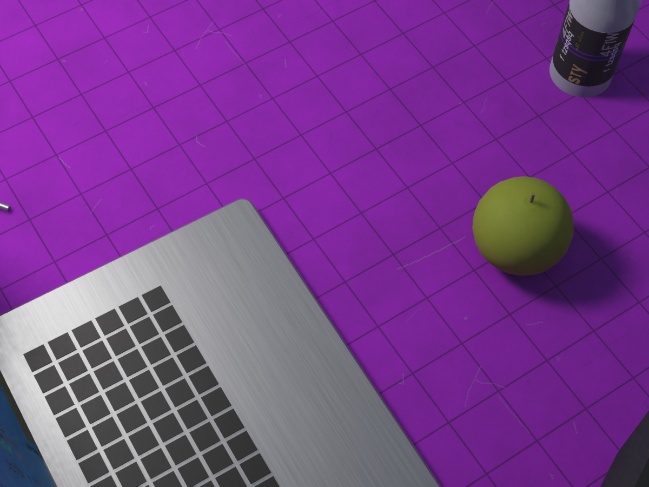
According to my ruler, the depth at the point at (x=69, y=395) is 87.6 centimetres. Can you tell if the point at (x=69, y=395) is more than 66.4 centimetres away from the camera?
yep
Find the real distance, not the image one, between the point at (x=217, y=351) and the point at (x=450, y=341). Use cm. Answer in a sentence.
It comes to 19.6 centimetres.
